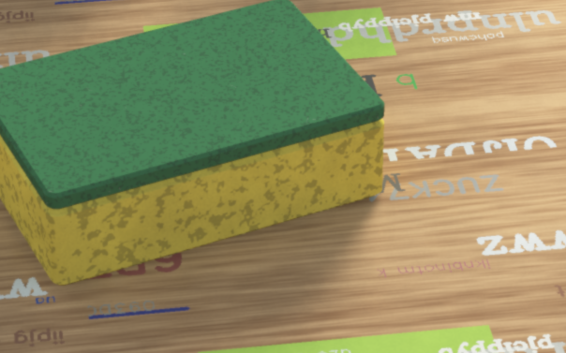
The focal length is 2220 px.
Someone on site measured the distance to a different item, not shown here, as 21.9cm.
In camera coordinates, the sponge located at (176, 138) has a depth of 67.6cm.
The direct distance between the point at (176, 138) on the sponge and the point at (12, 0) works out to 15.9cm.
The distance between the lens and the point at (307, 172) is 69.1cm.
